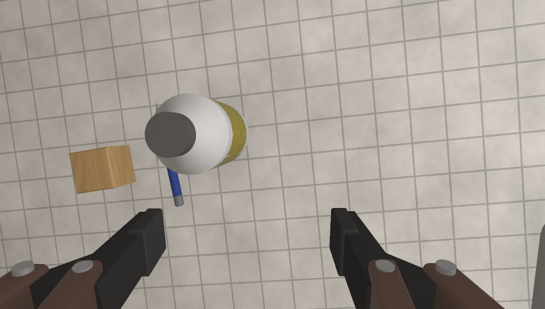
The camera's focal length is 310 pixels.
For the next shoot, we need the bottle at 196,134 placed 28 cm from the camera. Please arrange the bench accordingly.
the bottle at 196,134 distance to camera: 21.4 cm.
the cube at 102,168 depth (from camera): 29.9 cm.
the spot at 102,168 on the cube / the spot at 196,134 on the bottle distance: 14.3 cm.
